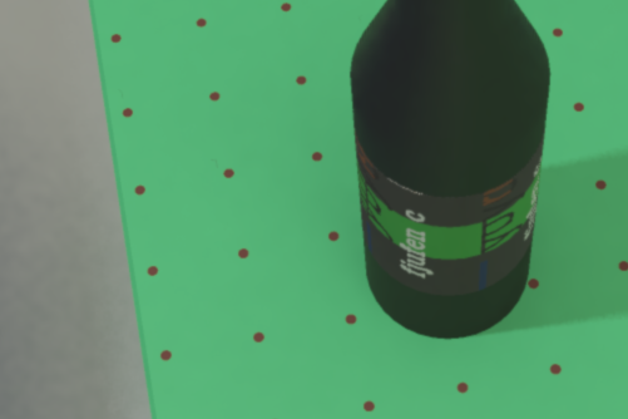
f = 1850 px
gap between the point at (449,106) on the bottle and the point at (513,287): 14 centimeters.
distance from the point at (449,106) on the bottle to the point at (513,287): 14 centimeters
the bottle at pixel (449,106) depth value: 53 centimeters
